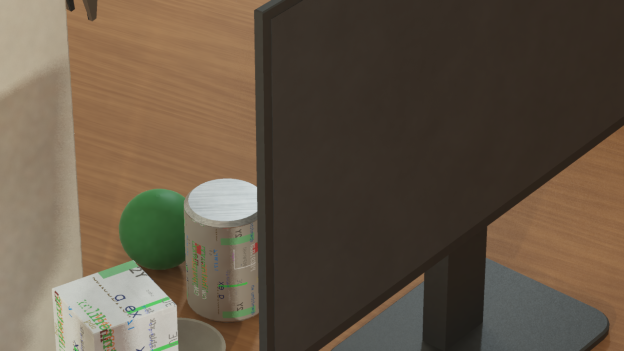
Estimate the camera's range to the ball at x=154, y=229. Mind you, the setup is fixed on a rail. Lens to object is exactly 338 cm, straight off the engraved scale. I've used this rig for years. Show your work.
Depth ≈ 338.0 cm (from the question)
There's nothing to calculate: the depth is 338.0 cm.
